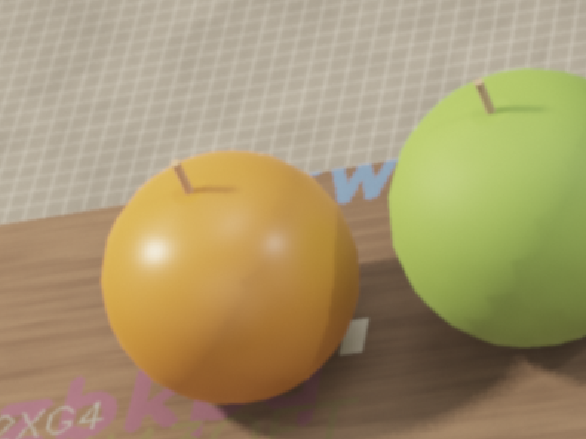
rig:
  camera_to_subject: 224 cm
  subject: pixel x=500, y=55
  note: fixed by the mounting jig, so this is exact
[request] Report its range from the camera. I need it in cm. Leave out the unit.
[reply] 224
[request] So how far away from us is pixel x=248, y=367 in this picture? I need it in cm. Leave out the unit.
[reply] 100.3
